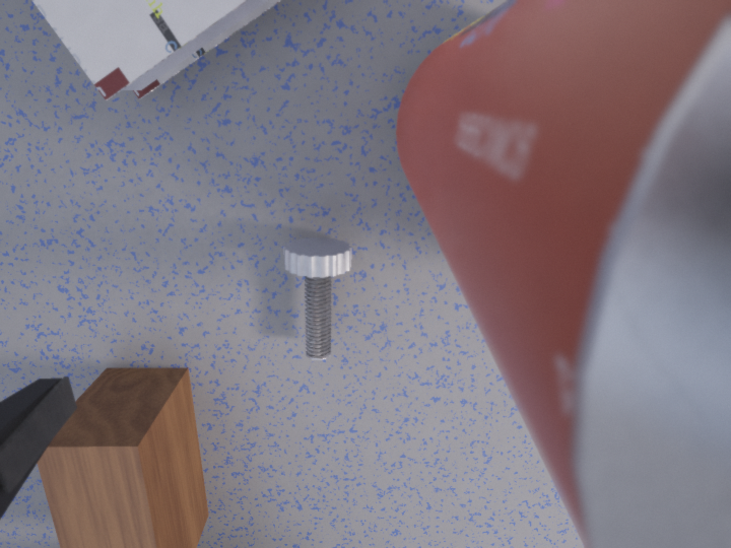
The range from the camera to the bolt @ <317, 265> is 135 mm.
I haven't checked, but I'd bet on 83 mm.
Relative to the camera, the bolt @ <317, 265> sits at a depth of 135 mm.
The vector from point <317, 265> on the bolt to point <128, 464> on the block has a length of 72 mm.
